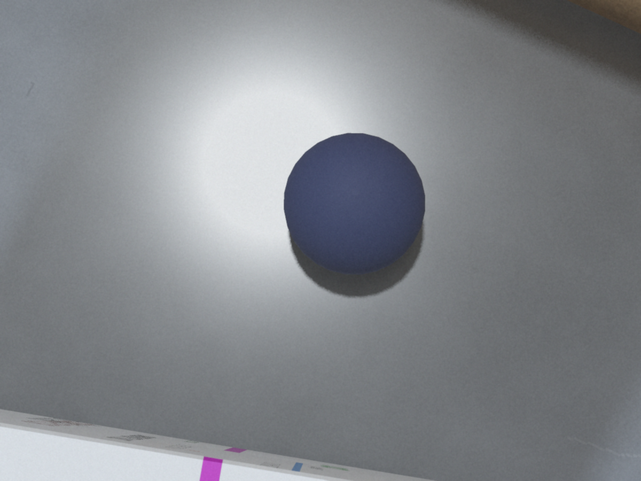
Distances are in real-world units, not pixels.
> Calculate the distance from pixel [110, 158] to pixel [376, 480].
~13.8 cm.
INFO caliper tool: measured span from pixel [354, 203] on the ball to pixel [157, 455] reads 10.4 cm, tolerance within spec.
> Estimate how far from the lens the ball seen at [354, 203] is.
~37.6 cm.
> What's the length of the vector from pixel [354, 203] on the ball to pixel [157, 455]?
10.4 cm.
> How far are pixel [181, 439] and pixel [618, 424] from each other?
~13.6 cm.
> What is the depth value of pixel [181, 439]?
~40.7 cm.
